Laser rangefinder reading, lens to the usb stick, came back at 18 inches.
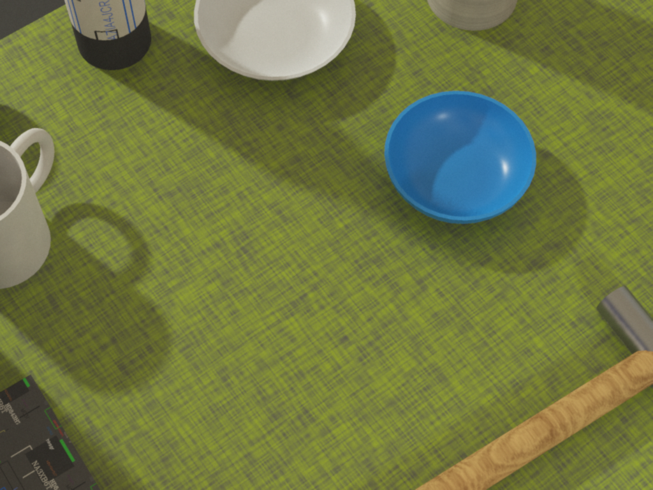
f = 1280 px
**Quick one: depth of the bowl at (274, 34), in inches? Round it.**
41

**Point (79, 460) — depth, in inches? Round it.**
34

